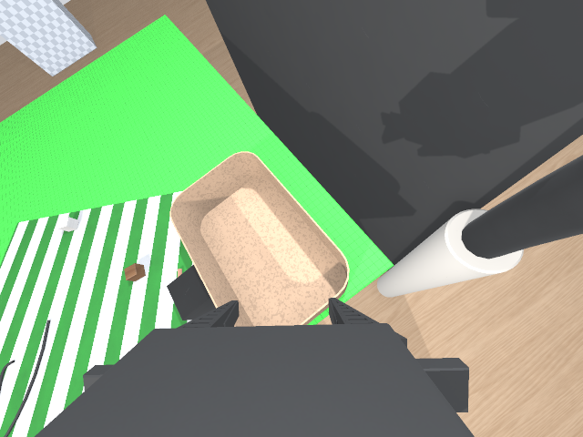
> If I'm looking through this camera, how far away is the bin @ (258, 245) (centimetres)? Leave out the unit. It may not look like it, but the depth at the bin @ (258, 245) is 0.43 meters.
43
